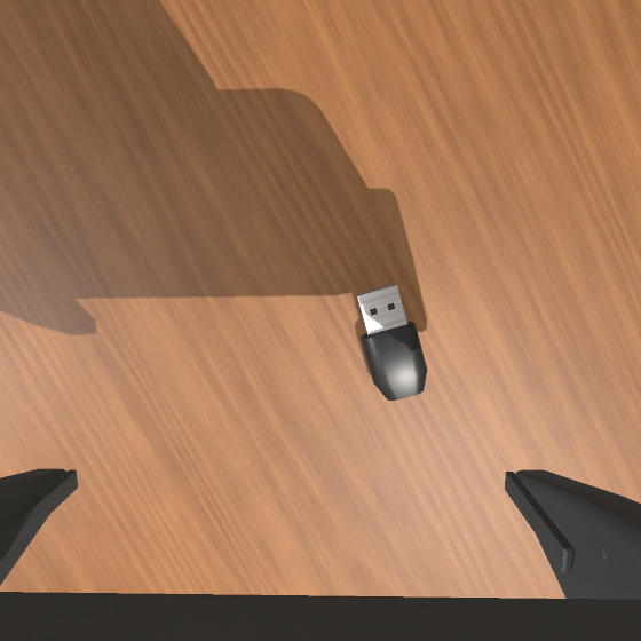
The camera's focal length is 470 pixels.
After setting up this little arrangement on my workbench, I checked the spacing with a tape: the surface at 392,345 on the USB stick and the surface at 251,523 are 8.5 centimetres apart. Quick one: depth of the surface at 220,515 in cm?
approximately 17.1 centimetres
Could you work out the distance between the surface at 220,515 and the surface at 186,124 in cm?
approximately 13.8 centimetres
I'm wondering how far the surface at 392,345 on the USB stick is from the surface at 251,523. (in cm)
8.5 centimetres
